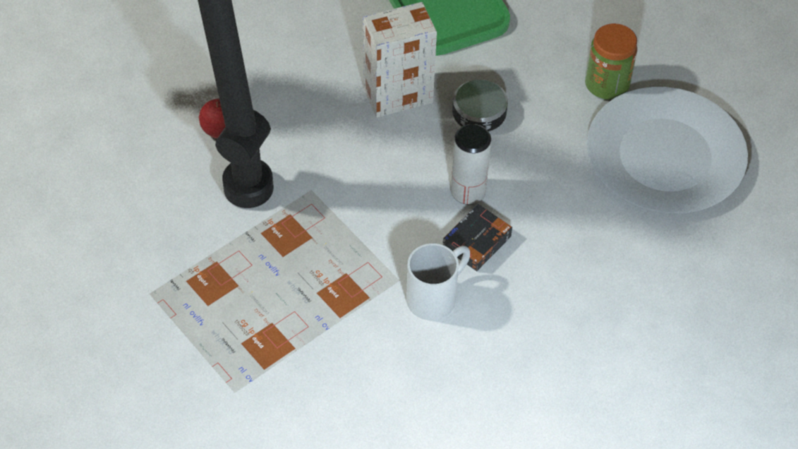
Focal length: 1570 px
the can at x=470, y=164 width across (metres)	0.05
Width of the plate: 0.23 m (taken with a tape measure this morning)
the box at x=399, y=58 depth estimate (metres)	2.24
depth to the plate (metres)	2.29
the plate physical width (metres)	0.23
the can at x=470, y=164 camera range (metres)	2.16
